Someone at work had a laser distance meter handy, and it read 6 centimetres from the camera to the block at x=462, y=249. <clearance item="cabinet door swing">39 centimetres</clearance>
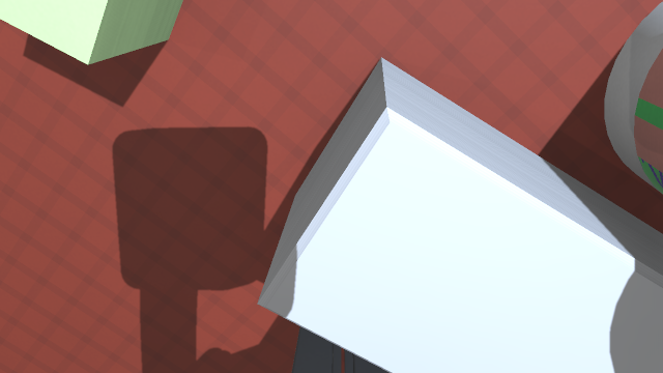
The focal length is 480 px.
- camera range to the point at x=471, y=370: 7 centimetres
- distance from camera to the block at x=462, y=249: 6 centimetres
